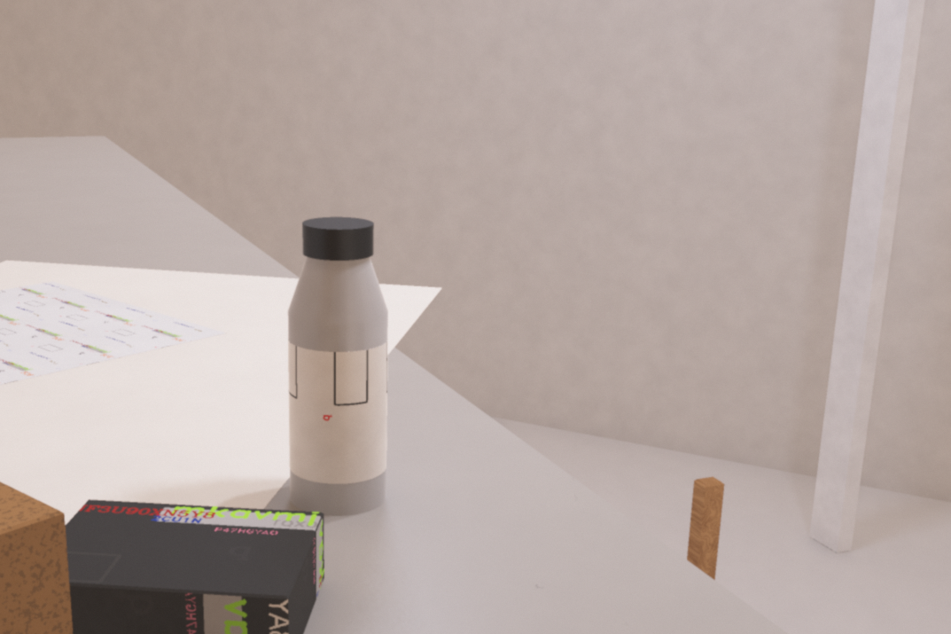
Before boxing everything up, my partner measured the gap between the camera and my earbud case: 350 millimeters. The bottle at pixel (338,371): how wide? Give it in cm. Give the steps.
Distance from the camera ≈ 52.5 cm
Edge pixels: (288, 366), (386, 366)
Span in the image = 386 - 288 = 98 px
Focal length ≈ 1230 px
True span = distance from the camera × span in the image / focal length = 52.5 × 98 / 1230 = 4.2 cm
